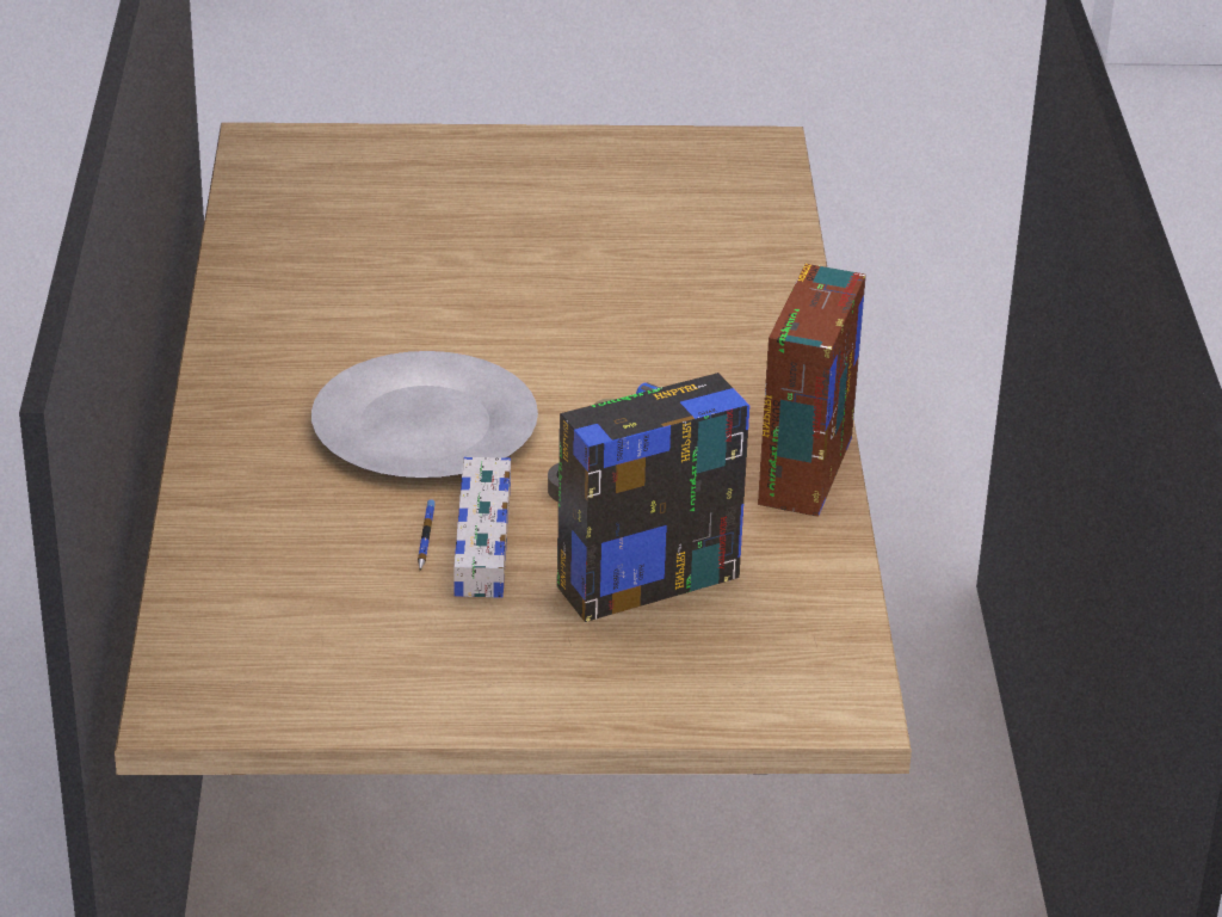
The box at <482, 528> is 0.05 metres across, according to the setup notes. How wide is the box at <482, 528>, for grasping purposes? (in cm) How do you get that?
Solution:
Real size = 5.0 cm (your figure)
There's nothing to calculate: the width is 5.0 cm.
